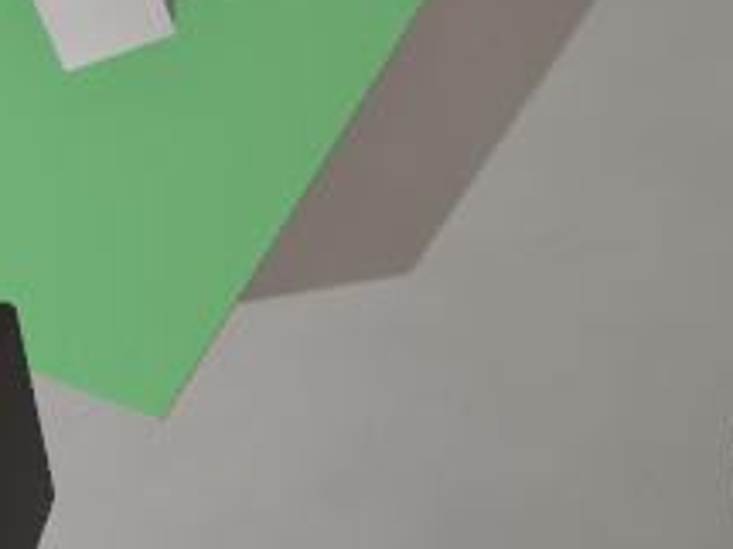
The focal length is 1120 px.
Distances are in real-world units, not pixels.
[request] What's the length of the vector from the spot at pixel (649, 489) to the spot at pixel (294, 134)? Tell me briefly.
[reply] Roughly 0.253 m in a straight line.
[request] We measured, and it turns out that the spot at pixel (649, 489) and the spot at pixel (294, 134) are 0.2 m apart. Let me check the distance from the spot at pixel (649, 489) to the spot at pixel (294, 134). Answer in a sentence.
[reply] That's given as 0.2 m.
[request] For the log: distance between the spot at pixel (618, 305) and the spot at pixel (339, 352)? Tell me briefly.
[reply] Straight line: 0.084 m.
